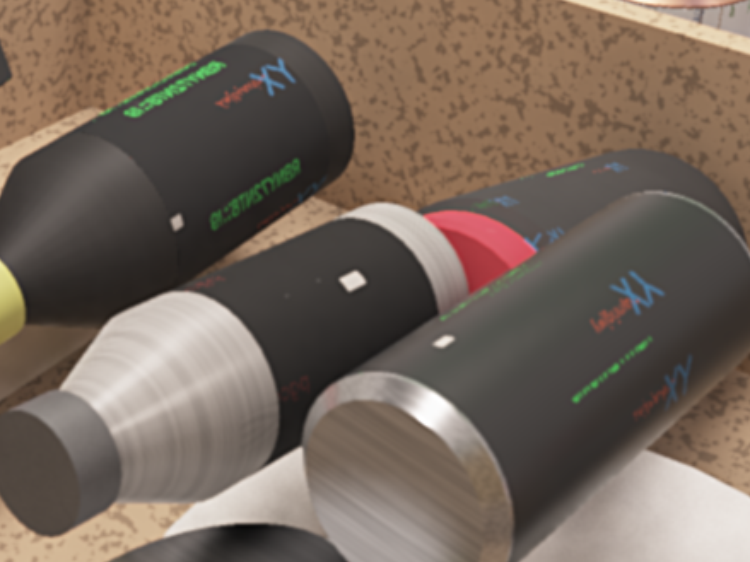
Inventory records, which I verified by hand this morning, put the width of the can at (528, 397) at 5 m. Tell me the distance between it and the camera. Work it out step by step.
5 m can't be right, so I'll go by the picture.
Physical size: about 5.1 cm
Edge pixels: (458, 303), (614, 477)
Size in the image = sqrt((614 - 458)^2 + (477 - 303)^2) = 234 px
Focal length: about 1670 px
Depth = focal length * physical size / size in the image = 1670 * 5.1 / 234 = 36.4 cm
